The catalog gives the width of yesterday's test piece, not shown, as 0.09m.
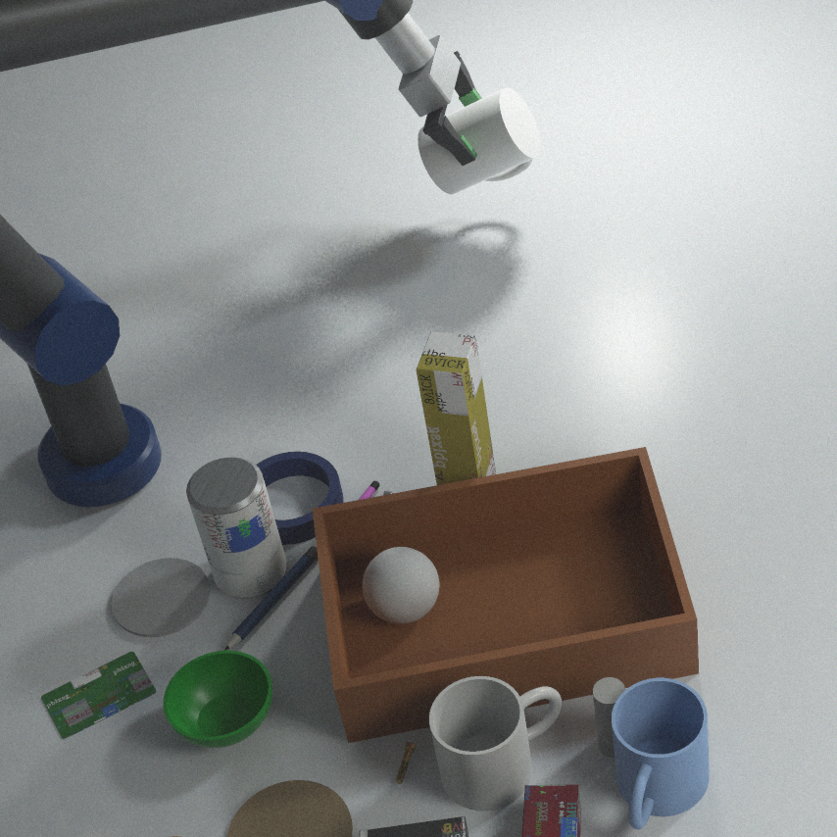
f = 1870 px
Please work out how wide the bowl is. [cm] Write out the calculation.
Distance ≈ 156.7 cm
Opposite edges: (164, 699), (271, 699)
Size in the image = 271 - 164 = 107 px
Real size = distance × size in the image / focal length = 156.7 × 107 / 1870 = 9.0 cm
